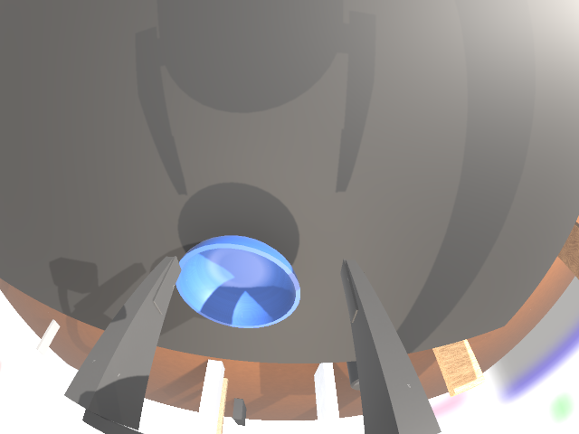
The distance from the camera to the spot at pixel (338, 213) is 5.5 inches.
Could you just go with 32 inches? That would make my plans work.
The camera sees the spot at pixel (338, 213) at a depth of 5.5 inches.
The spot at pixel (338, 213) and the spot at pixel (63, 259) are 10.9 inches apart.
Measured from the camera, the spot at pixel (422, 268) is 6.7 inches away.
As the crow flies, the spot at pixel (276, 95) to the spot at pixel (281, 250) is 3.8 inches.
